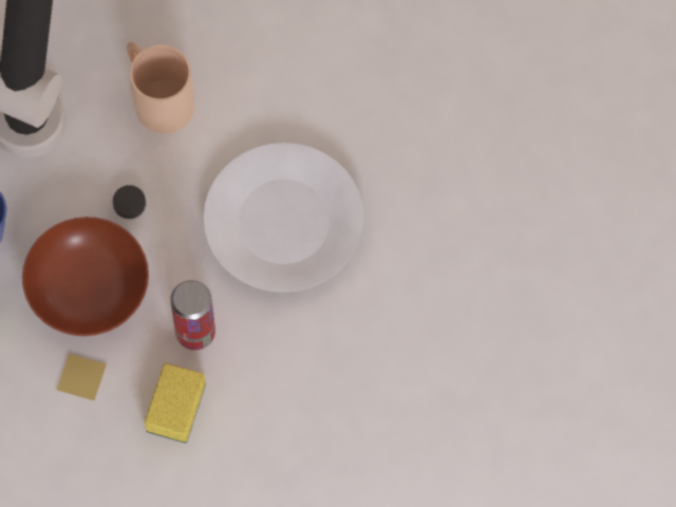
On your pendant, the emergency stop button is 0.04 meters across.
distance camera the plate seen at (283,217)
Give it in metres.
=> 3.78 meters
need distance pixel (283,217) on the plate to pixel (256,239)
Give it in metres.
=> 0.05 meters
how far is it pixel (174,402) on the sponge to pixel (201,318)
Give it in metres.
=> 0.13 meters
